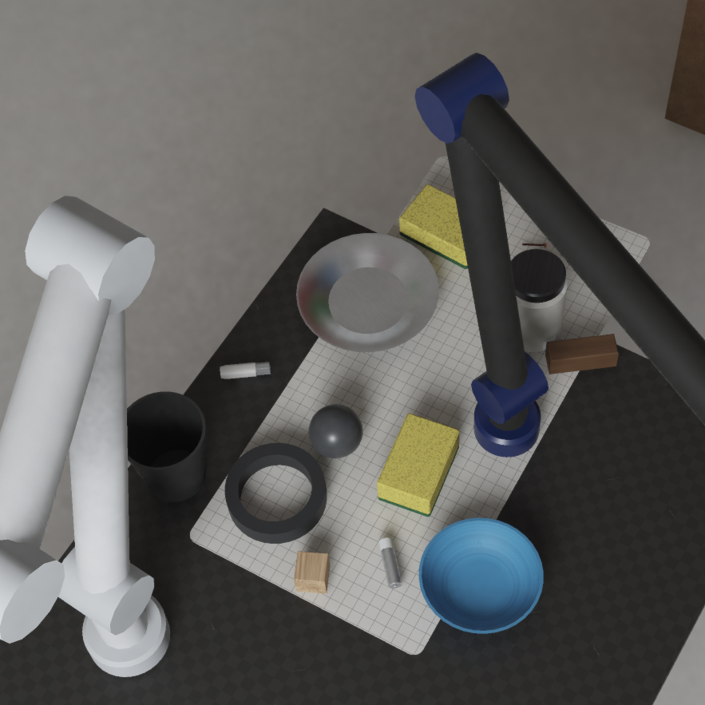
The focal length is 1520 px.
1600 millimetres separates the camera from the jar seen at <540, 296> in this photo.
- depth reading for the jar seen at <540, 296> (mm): 1600
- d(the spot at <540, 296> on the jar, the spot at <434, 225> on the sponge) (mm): 205
